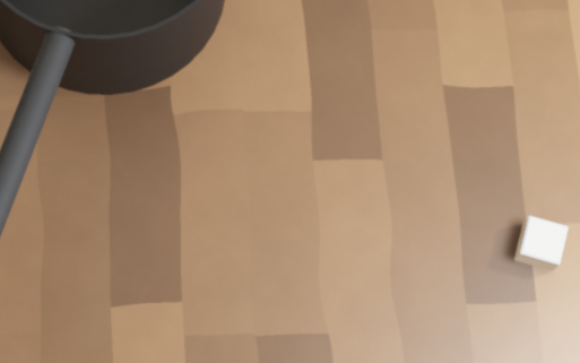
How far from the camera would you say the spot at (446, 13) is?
Maybe 49.5in.
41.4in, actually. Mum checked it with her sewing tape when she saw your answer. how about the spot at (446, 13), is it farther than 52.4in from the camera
No.
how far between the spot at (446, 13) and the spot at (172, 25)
It comes to 8.2in.
